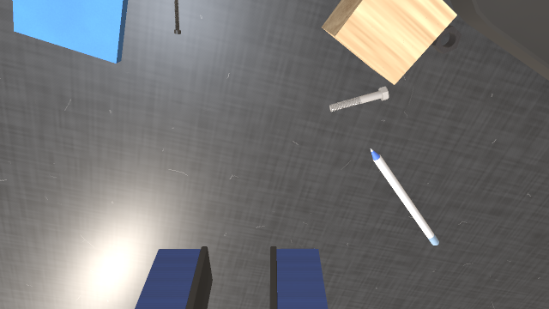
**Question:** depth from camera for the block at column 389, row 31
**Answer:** 175mm

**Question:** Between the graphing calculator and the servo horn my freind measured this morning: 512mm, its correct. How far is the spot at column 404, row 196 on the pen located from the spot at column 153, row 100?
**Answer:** 230mm

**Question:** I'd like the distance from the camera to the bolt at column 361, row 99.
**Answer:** 236mm

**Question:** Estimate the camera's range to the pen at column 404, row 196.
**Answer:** 281mm

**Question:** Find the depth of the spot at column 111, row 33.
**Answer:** 208mm

